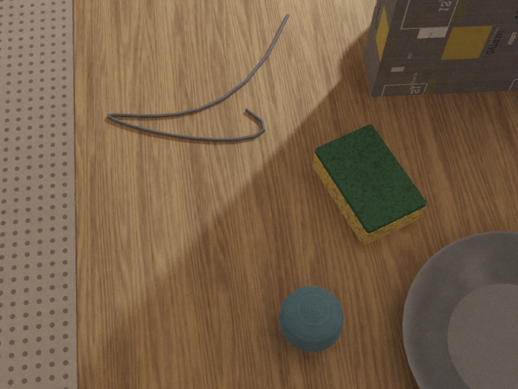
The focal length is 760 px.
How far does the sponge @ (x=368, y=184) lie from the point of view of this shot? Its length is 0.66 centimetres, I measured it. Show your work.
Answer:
0.66 centimetres can't be right, so I'll go by the picture.
Physical size ~ 10.4 cm
Endpoints: (339, 137), (397, 228)
Apparent size = sqrt((397 - 339)**2 + (228 - 137)**2) = 108 px
Depth = focal length * physical size / apparent size = 760 * 10.4 / 108 = 73.2 cm
